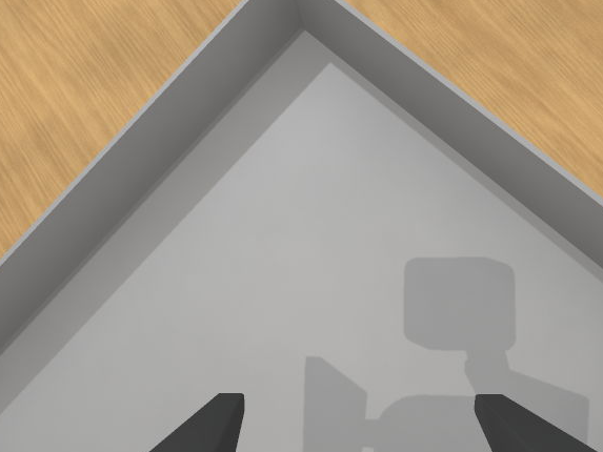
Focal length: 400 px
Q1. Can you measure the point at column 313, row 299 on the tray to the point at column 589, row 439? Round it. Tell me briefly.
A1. Roughly 12 centimeters in a straight line.

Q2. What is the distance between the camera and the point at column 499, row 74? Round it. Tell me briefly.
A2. About 19 centimeters.

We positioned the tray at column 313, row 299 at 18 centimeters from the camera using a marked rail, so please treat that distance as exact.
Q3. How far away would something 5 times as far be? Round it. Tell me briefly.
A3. That comes to 90 centimeters.

